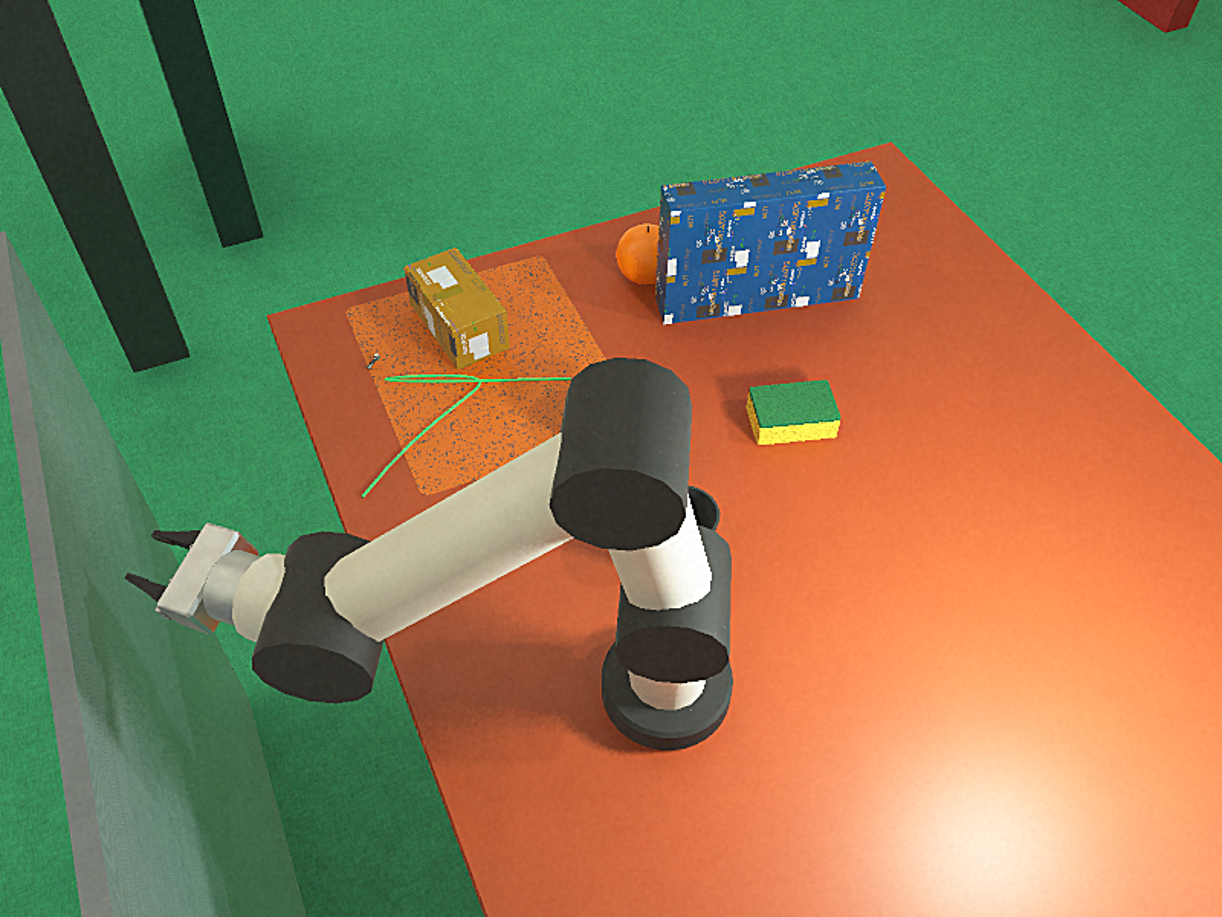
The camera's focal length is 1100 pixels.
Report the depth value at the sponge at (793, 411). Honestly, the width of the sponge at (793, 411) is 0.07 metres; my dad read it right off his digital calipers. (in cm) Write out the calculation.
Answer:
Real size = 7.0 cm (given)
Endpoints: (791, 384), (796, 440)
Size in pixels = sqrt((796 - 791)^2 + (440 - 384)^2) = 56 px
Depth = focal length * real size / size in pixels = 1100 * 7.0 / 56 = 137.5 cm
